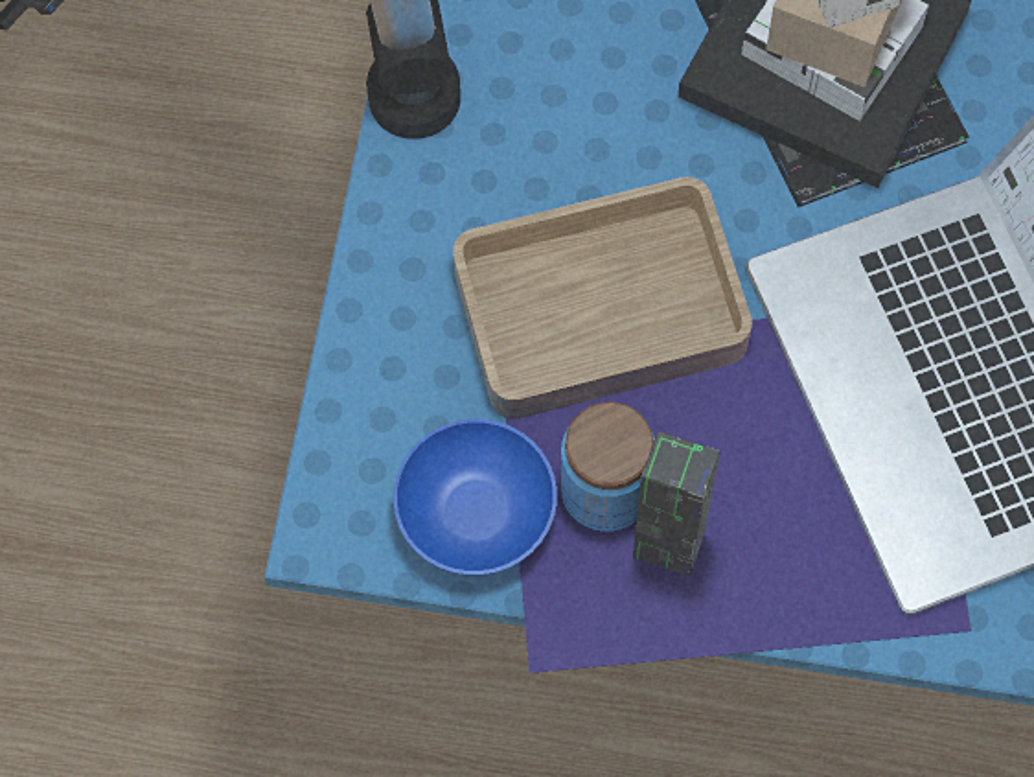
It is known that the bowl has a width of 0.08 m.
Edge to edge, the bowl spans 0.08 m.
